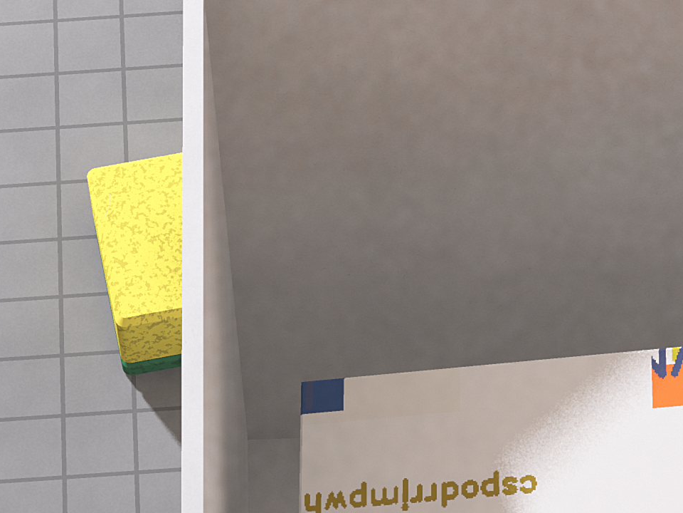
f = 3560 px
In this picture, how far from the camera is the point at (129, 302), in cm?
Around 105.5 centimeters.
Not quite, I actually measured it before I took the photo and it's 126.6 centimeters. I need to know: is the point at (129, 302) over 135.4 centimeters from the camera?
Nope.
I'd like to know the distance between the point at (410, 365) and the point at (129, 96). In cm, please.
Around 19.5 centimeters.
